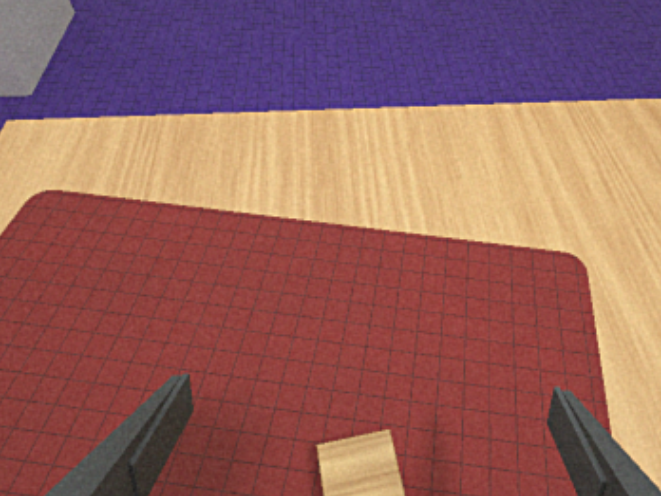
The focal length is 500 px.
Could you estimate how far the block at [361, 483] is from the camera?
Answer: Roughly 20 cm.
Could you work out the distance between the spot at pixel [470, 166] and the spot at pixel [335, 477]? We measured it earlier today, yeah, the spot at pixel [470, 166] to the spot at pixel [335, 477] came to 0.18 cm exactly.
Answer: About 24.1 cm, going by the photo. Is 0.18 cm a typo?
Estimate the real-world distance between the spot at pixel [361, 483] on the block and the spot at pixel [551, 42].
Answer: Roughly 215.7 cm.
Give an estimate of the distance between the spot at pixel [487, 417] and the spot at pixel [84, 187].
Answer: Roughly 30 cm.
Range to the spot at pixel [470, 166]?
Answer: Roughly 35.8 cm.
